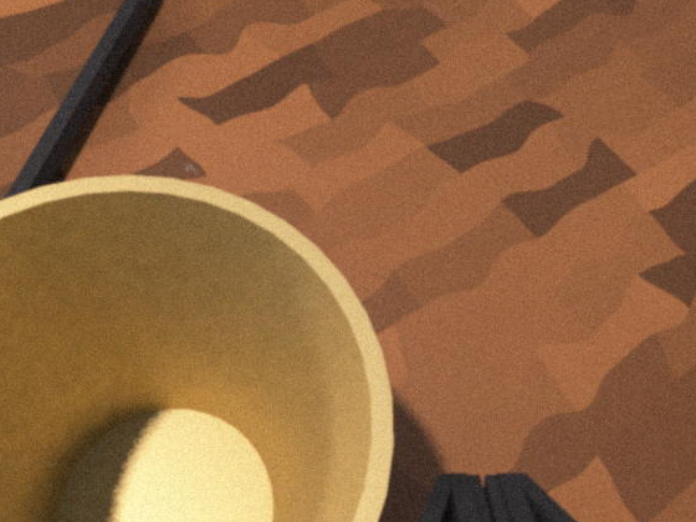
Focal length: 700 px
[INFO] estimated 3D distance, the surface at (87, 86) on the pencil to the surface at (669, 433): 7.6in.
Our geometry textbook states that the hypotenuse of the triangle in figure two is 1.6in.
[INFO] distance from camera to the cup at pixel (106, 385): 6in.
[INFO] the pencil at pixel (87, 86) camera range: 8.3in.
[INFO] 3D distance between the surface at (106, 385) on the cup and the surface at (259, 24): 5.7in.
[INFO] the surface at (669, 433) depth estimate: 7.4in.
